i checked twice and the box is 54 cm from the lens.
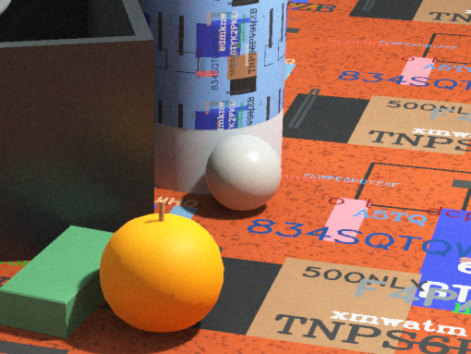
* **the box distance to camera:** 54 cm
